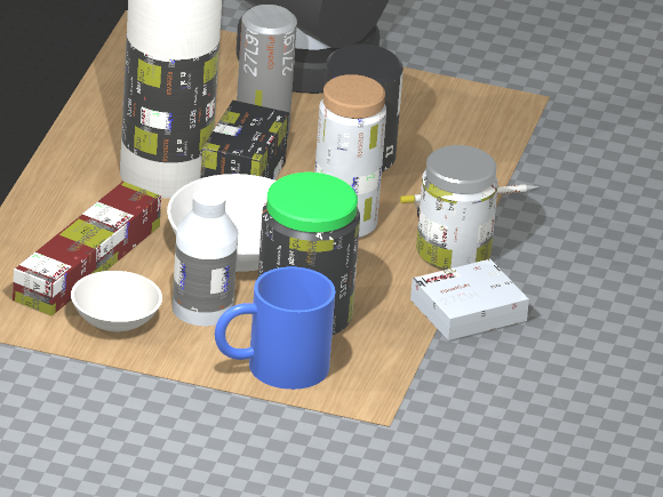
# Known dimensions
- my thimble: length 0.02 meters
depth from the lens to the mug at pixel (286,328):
4.73 meters
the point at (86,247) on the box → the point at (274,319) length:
0.24 meters
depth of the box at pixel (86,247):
4.87 meters
